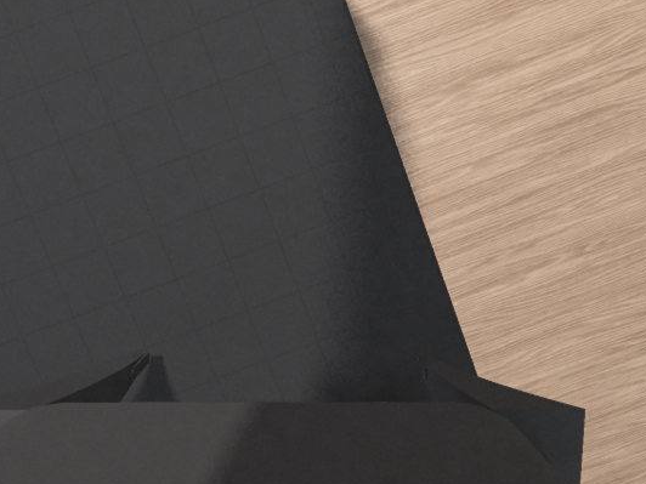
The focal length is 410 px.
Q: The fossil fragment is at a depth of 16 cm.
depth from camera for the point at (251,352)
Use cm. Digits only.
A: 17.6
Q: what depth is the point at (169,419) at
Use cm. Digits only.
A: 8.1
